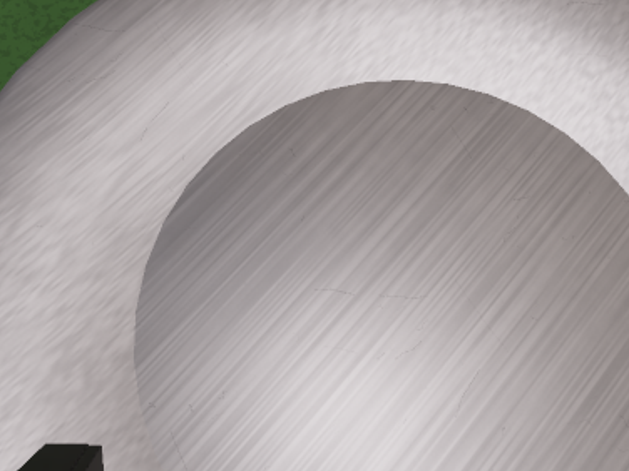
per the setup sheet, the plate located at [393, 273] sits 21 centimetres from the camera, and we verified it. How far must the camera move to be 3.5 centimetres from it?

17.5 centimetres

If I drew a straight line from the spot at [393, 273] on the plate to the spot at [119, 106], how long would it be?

10.1 centimetres

